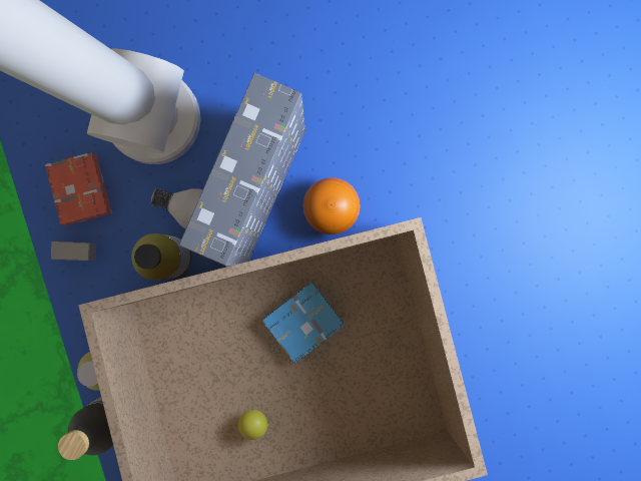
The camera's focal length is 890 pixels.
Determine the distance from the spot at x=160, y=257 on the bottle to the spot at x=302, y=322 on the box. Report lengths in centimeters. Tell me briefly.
About 22.9cm, straight-line.
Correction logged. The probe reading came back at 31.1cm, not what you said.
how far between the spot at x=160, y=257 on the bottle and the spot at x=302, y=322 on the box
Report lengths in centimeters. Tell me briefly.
It comes to 31.1cm.
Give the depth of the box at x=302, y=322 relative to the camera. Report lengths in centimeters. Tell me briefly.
That's 162.5cm.
